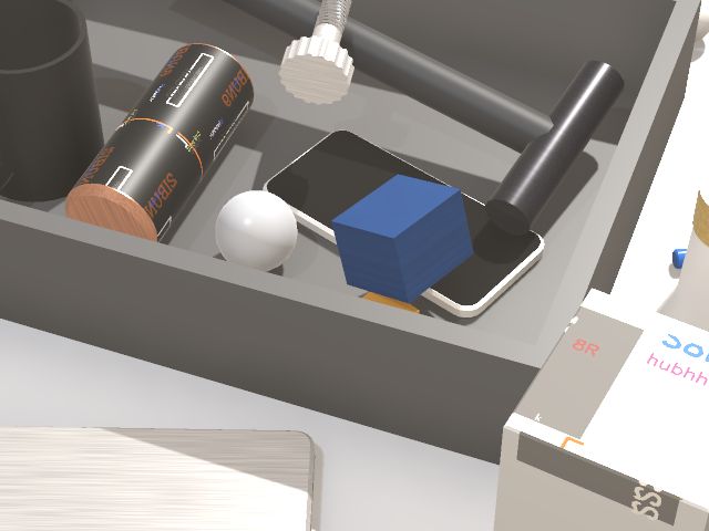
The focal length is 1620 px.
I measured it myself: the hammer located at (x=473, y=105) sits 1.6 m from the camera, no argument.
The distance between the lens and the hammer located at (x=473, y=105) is 1.6 m.
